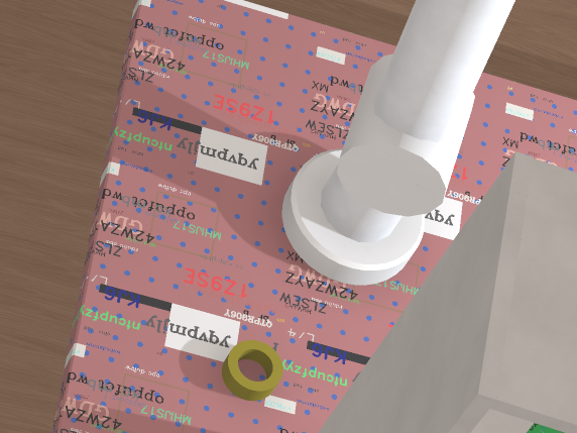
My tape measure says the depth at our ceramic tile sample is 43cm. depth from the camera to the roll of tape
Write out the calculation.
Physical size ~ 5.0 cm
Edges: (228, 354), (276, 386)
Size in pixels = sqrt((276 - 228)**2 + (386 - 354)**2) = 58 px
Focal length ~ 3100 px
Depth = focal length * physical size / size in pixels = 3100 * 5.0 / 58 = 267.2 cm
